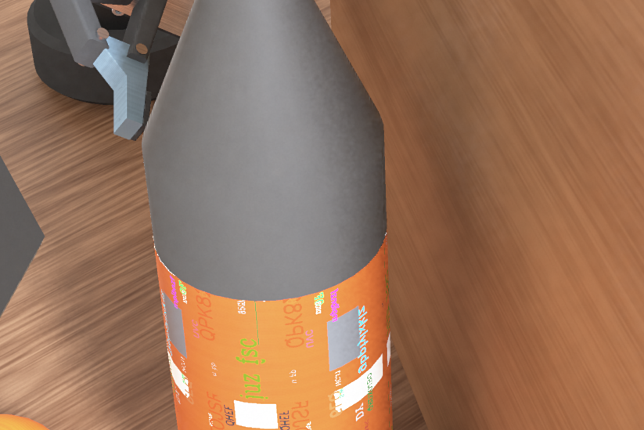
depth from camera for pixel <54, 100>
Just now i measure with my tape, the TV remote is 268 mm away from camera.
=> 913 mm.
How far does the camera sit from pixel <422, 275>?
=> 664 mm.
